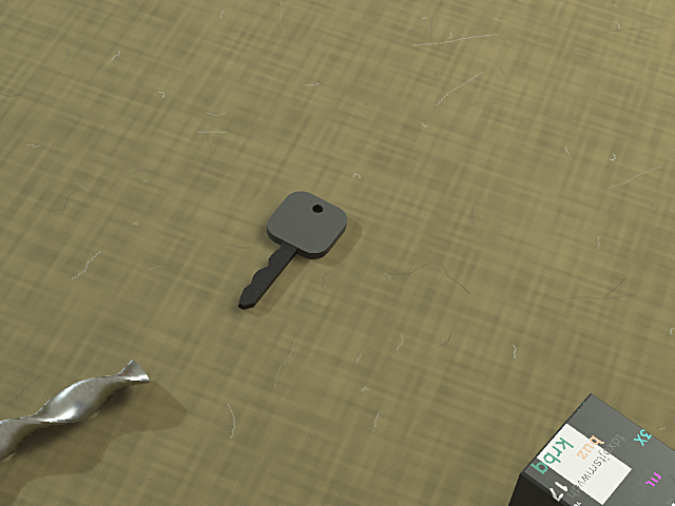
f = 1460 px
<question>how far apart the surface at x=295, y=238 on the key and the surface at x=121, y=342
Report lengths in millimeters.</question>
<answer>Roughly 74 mm.</answer>
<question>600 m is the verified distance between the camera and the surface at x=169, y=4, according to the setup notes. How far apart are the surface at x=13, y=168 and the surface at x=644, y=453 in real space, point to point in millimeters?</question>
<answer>Approximately 252 mm.</answer>
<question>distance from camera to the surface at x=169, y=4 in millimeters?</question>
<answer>That 600 m doesn't fit this picture. I'd estimate 601 mm.</answer>
